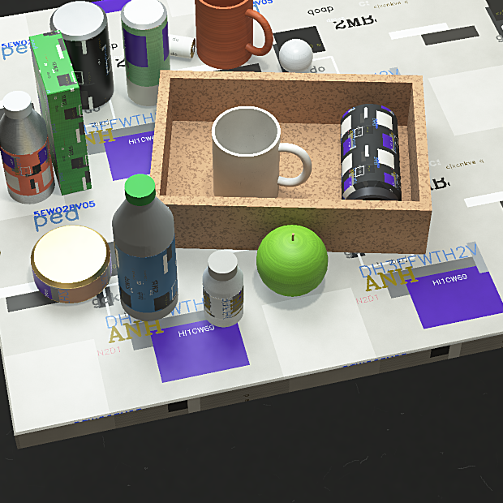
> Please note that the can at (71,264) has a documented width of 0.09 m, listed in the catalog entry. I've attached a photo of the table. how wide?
The stated value is 0.09 m.
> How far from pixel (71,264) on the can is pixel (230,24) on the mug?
I get 0.4 m.
